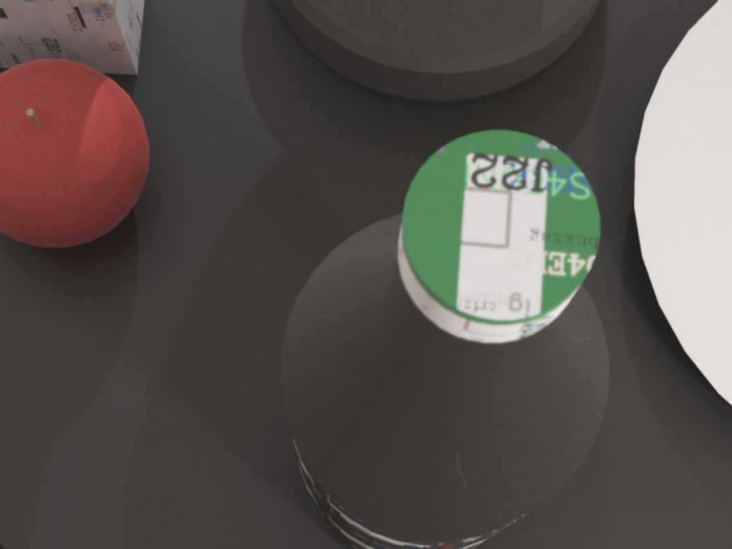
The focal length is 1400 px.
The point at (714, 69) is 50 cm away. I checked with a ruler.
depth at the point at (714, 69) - 50 cm.
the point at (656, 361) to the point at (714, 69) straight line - 11 cm.
